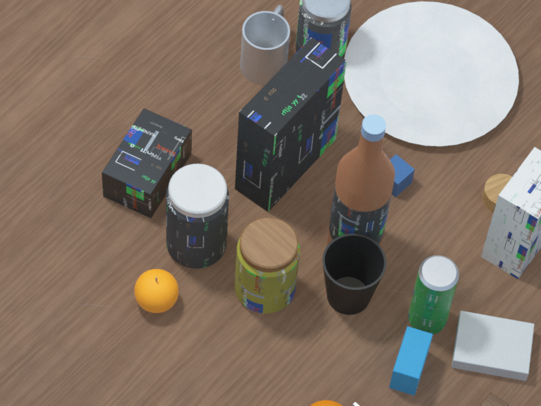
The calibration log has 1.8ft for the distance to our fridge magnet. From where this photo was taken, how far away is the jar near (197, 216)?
Approx. 8ft
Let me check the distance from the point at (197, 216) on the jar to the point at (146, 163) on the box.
Approx. 0.5ft
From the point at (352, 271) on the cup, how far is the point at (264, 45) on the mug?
Approx. 1.3ft
